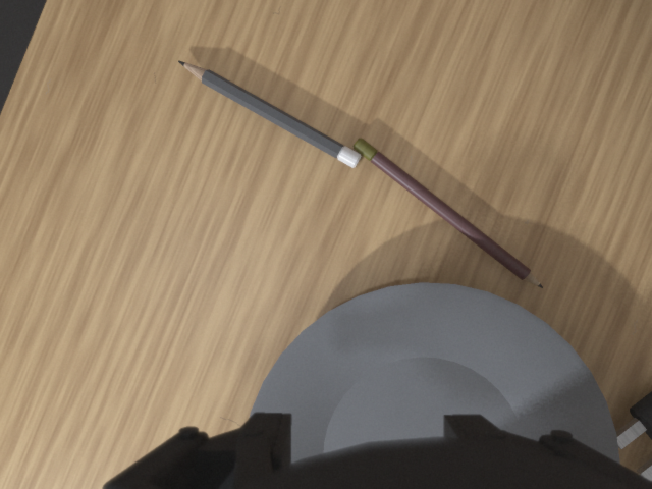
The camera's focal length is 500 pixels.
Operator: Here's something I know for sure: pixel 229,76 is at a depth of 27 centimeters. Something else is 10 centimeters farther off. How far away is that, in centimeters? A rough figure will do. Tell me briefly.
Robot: It works out to 37 centimeters.
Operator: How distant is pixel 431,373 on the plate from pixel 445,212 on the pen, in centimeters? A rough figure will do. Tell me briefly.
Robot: 9 centimeters
